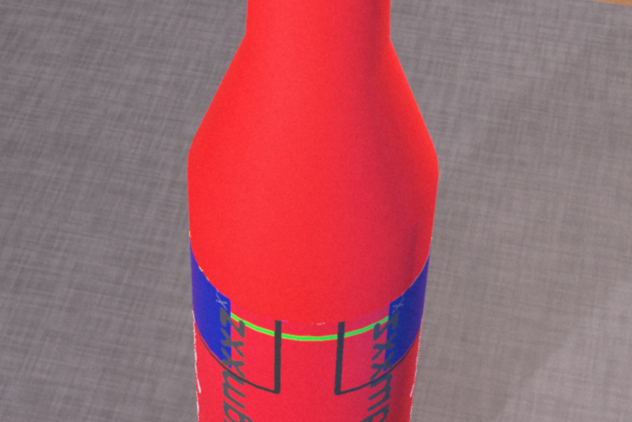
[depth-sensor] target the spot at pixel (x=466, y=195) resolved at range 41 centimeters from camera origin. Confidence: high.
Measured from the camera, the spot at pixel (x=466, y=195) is 41 centimeters away.
